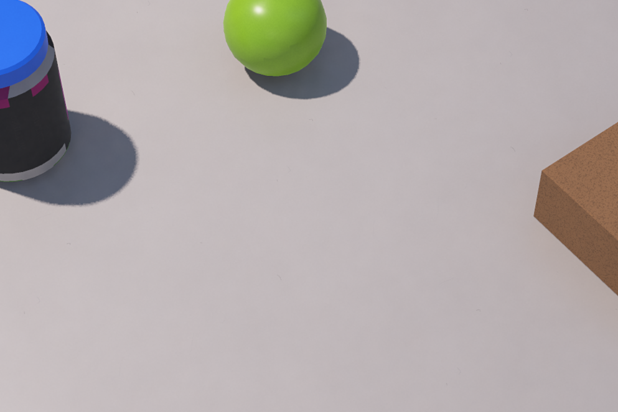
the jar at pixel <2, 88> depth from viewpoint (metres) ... 0.89
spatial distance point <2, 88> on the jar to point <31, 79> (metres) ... 0.02
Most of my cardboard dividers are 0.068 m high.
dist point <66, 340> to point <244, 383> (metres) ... 0.11
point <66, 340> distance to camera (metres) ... 0.89
